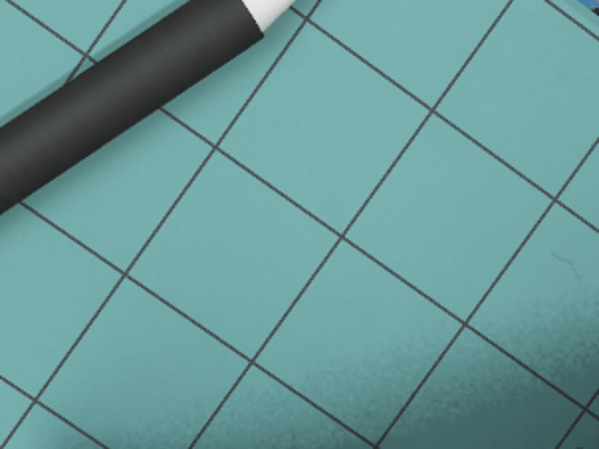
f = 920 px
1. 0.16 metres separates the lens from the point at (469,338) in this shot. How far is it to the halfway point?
0.08 metres
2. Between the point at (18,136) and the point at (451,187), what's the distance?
approx. 0.07 metres
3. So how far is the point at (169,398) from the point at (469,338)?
approx. 0.05 metres
